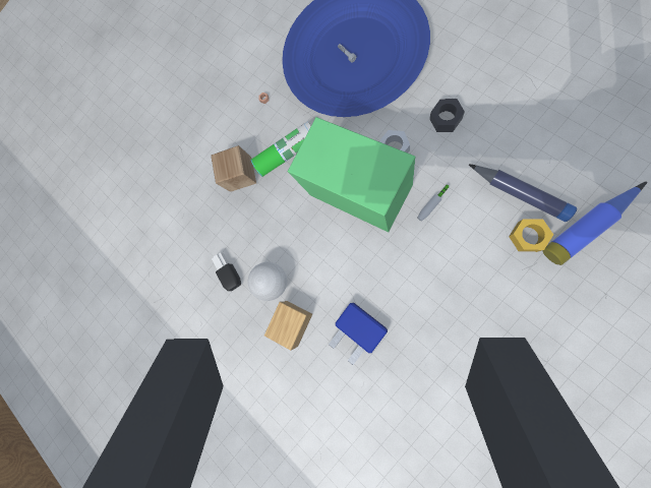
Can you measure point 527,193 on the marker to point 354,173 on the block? 0.149 metres
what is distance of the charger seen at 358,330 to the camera 0.291 metres
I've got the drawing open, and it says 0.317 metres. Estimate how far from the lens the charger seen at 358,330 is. 0.317 metres
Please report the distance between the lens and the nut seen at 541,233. 0.3 metres
